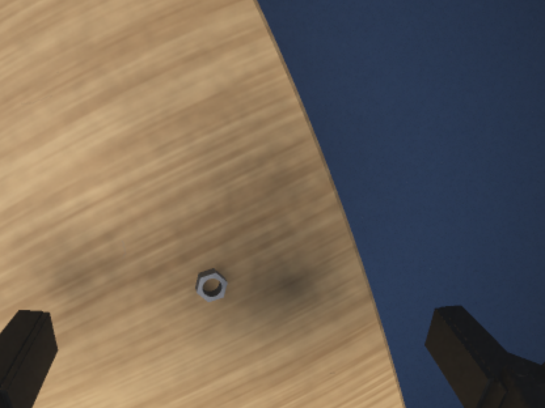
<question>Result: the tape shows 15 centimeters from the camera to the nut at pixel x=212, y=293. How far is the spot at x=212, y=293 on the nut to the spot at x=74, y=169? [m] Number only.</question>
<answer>0.064</answer>
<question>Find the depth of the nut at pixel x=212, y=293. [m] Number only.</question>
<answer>0.15</answer>
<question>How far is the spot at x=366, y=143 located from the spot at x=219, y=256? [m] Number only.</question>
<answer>1.028</answer>
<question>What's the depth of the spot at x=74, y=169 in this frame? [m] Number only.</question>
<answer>0.13</answer>
